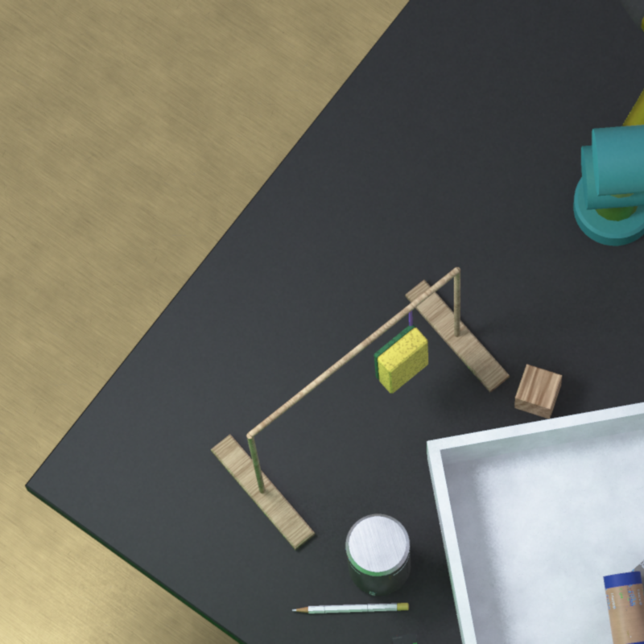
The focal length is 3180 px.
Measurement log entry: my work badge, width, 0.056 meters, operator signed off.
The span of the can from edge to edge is 0.07 meters.
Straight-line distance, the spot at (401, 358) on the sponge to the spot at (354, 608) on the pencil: 0.32 meters.
